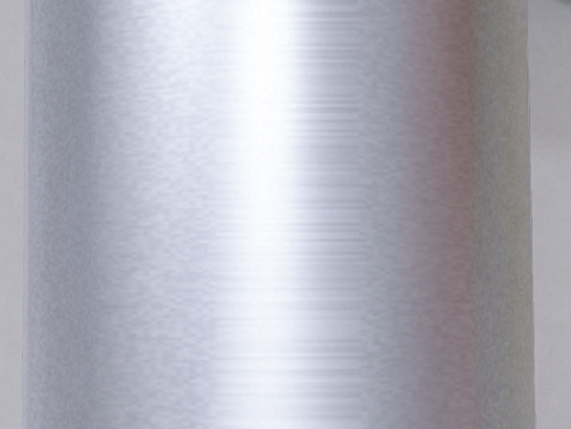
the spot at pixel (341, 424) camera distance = 17.7 cm
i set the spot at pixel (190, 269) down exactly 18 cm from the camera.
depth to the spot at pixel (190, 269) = 18 cm
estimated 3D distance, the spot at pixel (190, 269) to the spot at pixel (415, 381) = 3.3 cm
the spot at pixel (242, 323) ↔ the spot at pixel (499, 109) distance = 4.9 cm
